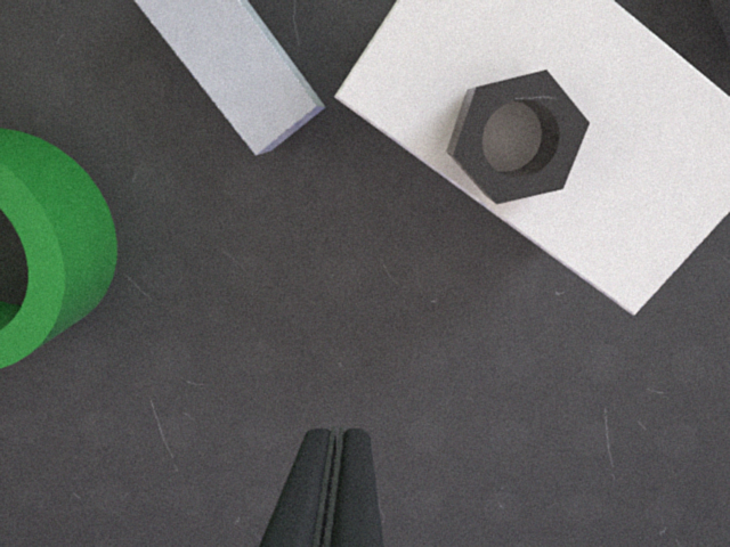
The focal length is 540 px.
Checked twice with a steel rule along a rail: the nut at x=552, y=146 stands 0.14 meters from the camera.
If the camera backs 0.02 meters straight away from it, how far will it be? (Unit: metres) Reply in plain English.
Going by the figure you gave, it's 0.16 meters.
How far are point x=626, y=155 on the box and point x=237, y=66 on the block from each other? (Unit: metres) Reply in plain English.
0.139 meters
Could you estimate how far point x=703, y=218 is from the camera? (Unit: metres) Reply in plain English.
0.156 meters from the camera.
